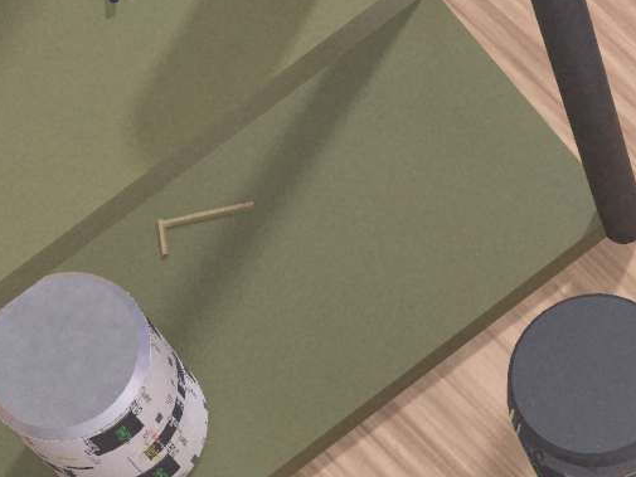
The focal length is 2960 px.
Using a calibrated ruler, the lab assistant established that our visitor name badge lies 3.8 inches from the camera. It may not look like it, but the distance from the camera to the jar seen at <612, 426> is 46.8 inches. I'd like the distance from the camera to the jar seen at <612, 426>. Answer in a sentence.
The camera is 46.8 inches from the jar seen at <612, 426>.
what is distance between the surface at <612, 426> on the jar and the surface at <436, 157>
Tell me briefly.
Straight line: 9.7 inches.
